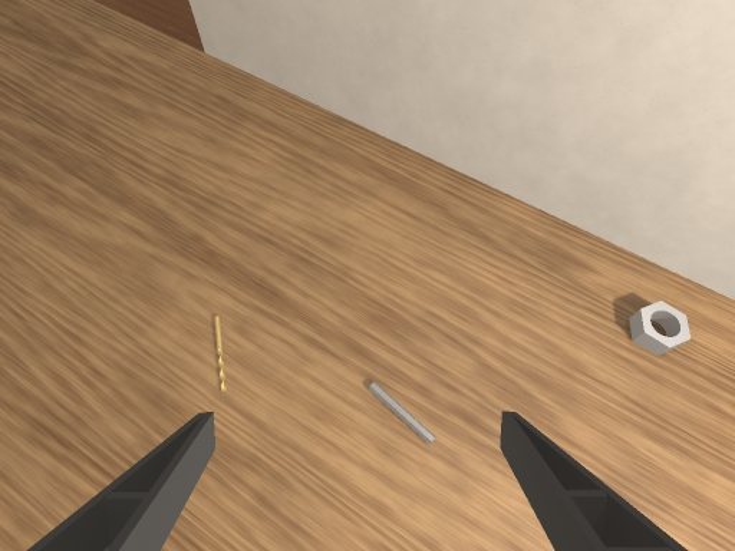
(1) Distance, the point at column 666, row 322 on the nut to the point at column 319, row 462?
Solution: 0.324 meters
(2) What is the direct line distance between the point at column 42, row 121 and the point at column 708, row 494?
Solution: 0.737 meters
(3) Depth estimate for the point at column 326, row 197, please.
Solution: 0.489 meters
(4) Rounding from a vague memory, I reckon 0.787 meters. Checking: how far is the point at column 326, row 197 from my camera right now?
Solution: 0.489 meters
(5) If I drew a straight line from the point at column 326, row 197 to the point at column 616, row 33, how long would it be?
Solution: 0.402 meters
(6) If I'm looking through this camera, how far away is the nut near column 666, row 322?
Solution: 0.417 meters
